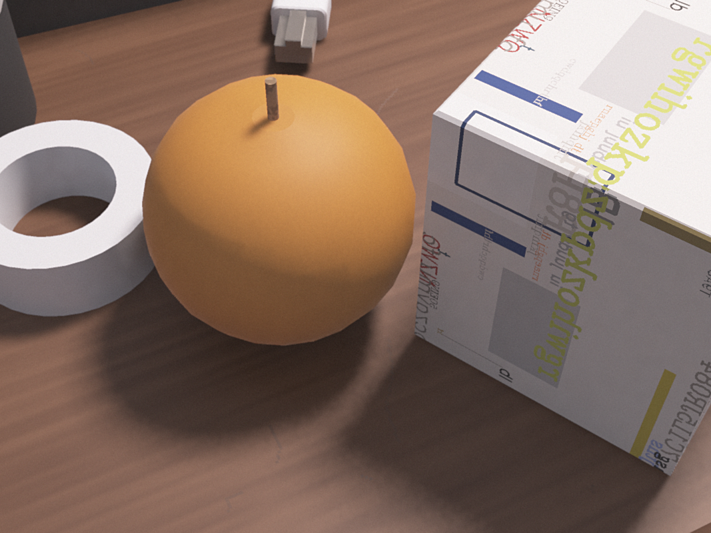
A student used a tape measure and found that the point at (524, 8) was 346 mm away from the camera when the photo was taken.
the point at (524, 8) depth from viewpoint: 346 mm
